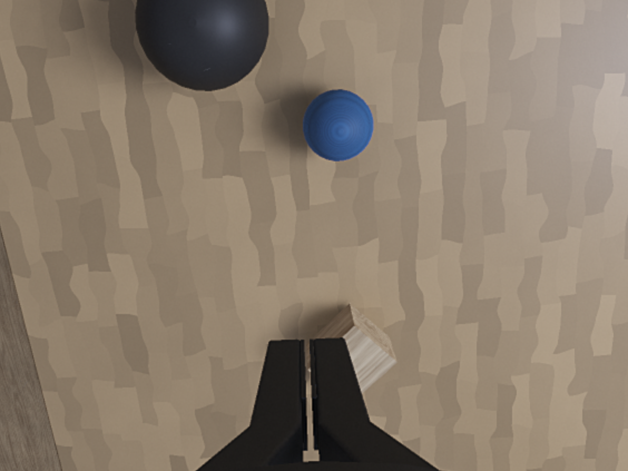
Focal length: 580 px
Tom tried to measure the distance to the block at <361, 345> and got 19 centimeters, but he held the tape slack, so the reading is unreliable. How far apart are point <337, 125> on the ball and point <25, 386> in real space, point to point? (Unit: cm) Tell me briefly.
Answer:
Roughly 145.8 centimeters in a straight line.
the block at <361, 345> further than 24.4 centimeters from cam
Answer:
yes
